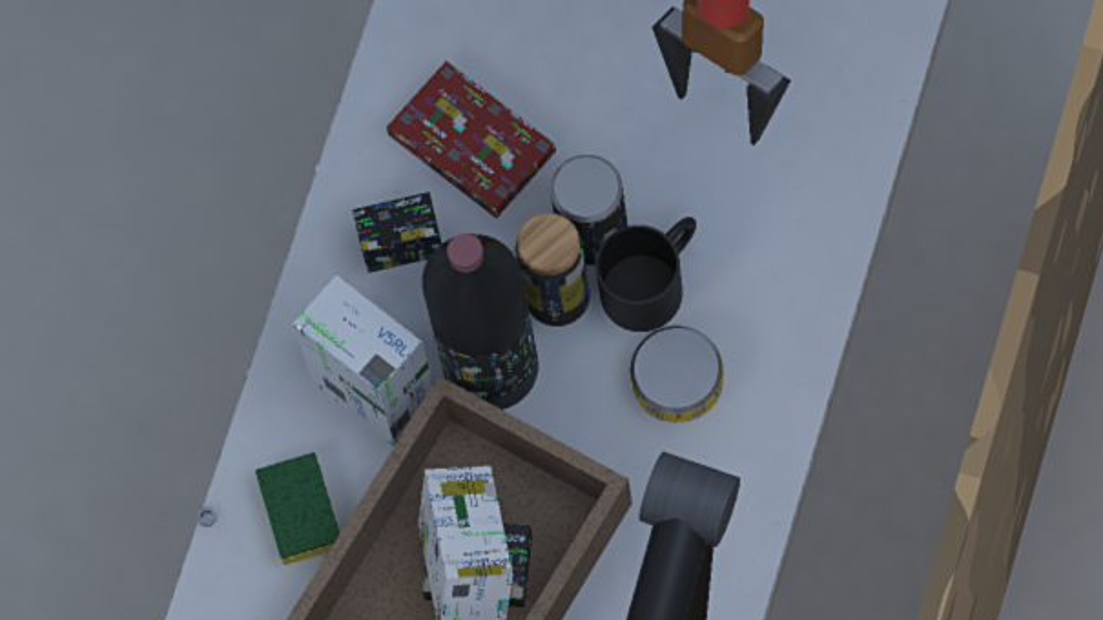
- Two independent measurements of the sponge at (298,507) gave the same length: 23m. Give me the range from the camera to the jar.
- 4.25m
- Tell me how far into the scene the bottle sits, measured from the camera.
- 4.14m
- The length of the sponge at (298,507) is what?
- I think there's been a mix-up: it looks like 0.09m, not 23m.
